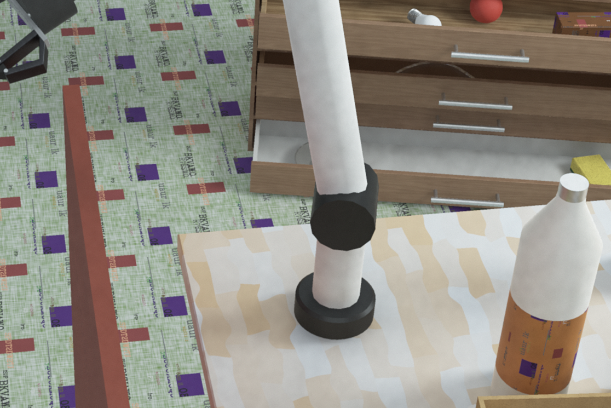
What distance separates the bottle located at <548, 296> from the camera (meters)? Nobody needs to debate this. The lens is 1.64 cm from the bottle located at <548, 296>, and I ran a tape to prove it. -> I think there's been a mix-up: it looks like 1.64 m, not 1.64 cm.
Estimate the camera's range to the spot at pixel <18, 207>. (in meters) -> 3.06 m
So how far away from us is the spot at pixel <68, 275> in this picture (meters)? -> 2.92 m
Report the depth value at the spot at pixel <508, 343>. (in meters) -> 1.71 m
